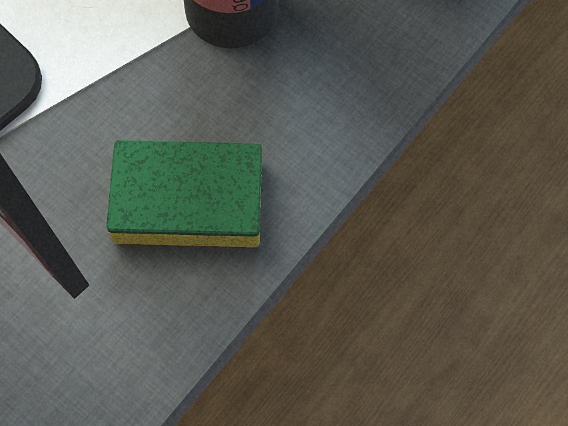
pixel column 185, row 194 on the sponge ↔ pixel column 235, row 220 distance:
1.3 inches
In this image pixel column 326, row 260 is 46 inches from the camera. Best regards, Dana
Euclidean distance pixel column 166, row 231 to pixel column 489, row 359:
29.3 inches
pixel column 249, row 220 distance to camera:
19.2 inches
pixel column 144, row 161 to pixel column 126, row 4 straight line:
4.9 inches
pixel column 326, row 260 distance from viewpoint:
46 inches
